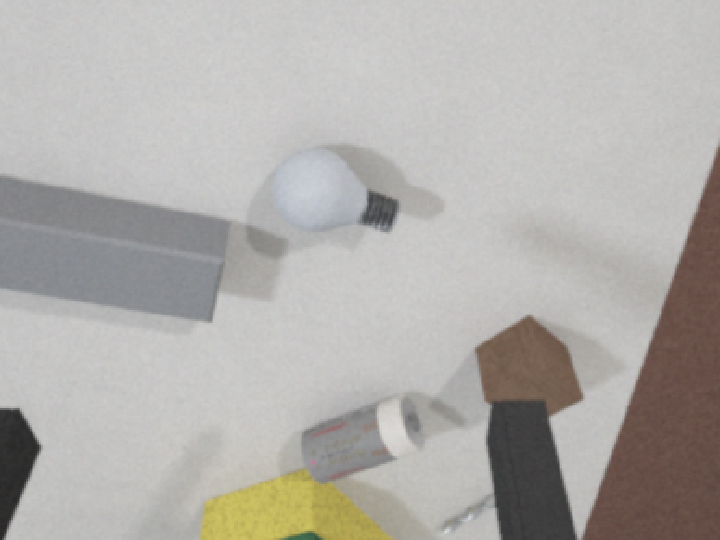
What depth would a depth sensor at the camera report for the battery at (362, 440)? around 30.1 cm
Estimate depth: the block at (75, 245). around 22.3 cm
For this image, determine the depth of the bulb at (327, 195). around 21 cm
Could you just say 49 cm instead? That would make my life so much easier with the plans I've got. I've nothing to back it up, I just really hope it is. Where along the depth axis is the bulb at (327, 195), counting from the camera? around 21 cm
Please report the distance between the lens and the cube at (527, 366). around 26.7 cm
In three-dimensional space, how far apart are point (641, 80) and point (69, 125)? around 17.4 cm
